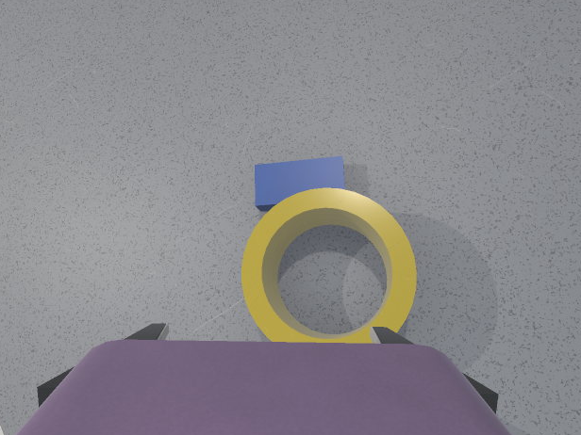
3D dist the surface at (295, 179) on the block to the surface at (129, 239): 14.5 cm
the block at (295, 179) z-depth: 27.6 cm
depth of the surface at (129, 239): 30.6 cm
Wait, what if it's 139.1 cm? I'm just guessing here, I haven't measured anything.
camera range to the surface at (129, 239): 30.6 cm
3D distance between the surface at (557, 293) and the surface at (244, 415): 24.7 cm
